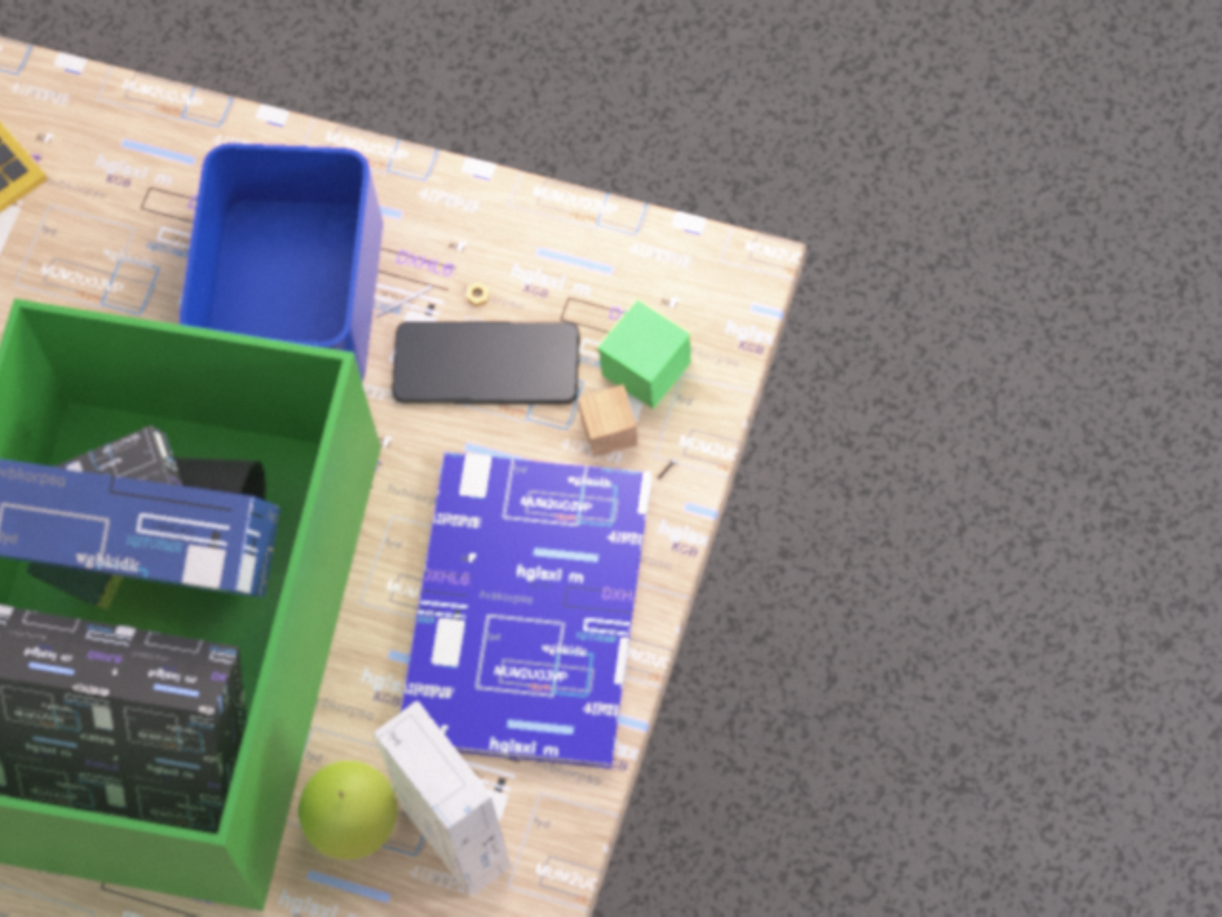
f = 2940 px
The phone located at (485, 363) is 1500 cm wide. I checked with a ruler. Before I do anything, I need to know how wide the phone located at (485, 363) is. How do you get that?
1500 cm can't be right, so I'll go by the picture.
Distance from the camera: about 233.7 cm
Edges: (485, 321), (485, 404)
Span in the image = 404 - 321 = 83 px
Physical span = distance from the camera * span in the image / focal length = 233.7 * 83 / 2940 = 6.6 cm
